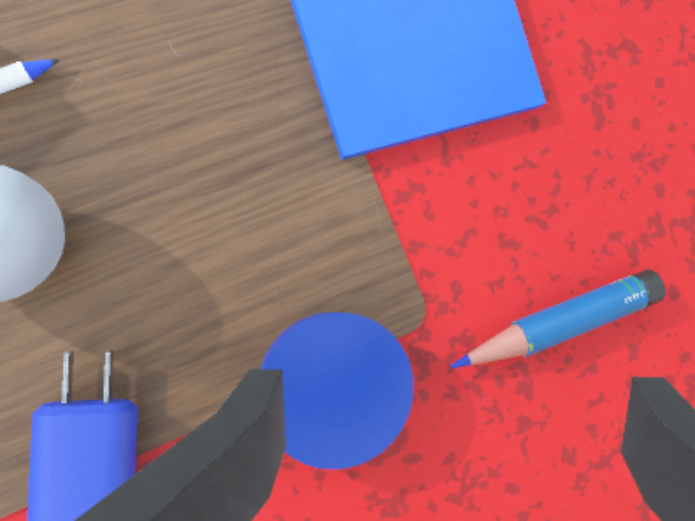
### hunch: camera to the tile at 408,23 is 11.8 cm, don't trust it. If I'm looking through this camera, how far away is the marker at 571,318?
Around 25.4 cm.

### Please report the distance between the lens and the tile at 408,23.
Approximately 26 cm.

